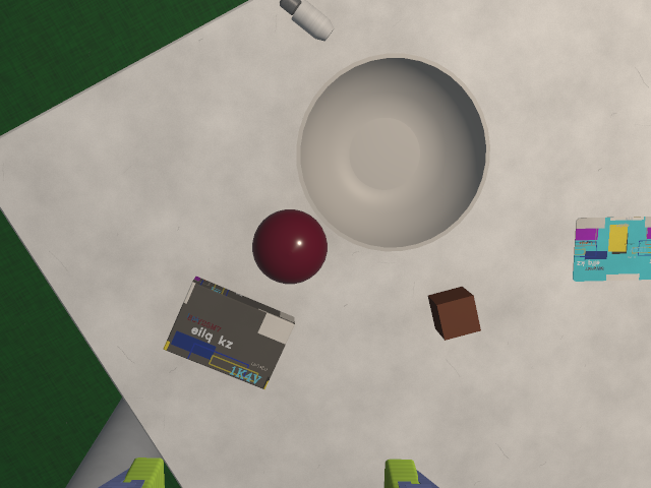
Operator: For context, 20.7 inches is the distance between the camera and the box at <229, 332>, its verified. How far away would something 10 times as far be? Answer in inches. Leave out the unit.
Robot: 207
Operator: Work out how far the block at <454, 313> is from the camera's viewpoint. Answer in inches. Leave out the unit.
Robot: 20.8
